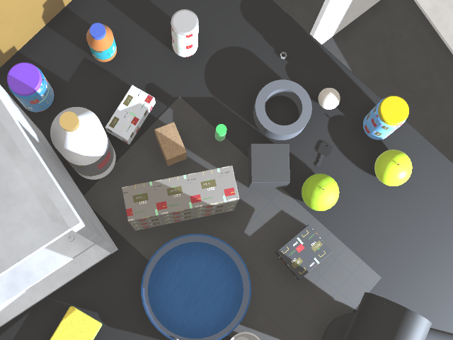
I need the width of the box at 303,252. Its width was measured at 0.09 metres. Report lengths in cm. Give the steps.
Actual span ≈ 9.0 cm (given)
So the width is 9.0 cm.
